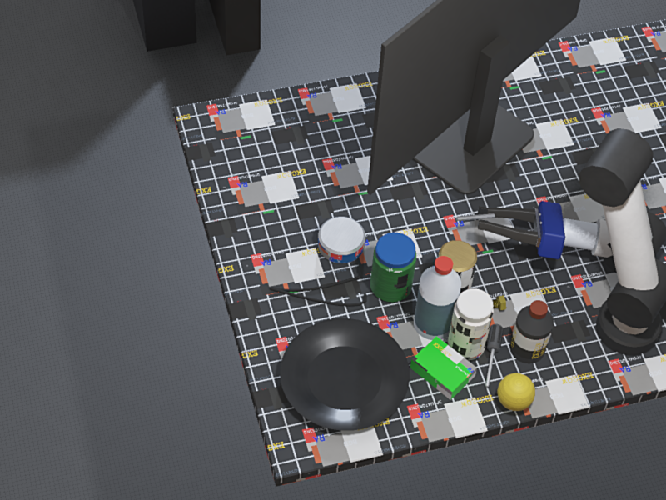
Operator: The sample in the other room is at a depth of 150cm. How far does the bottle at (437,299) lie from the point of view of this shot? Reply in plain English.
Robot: Measured from the camera, the bottle at (437,299) is 242cm away.
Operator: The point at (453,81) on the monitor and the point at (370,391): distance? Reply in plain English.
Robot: The point at (453,81) on the monitor and the point at (370,391) are 56cm apart.
